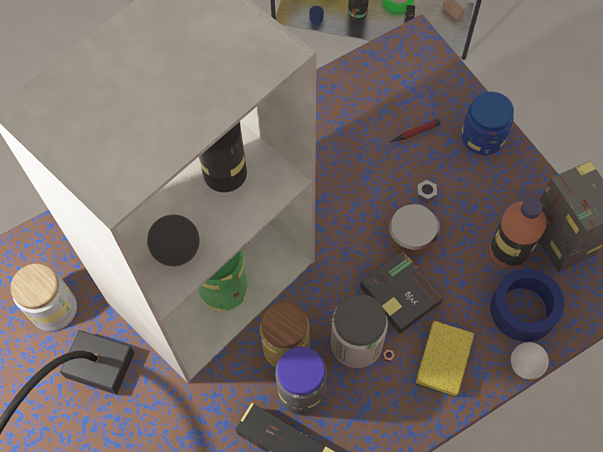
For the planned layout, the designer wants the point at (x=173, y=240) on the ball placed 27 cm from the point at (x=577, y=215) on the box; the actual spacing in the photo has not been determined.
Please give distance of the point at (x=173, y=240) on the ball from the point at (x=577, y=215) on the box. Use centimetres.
approx. 61.3 centimetres
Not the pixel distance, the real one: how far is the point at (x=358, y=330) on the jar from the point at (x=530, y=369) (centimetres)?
approx. 27.8 centimetres
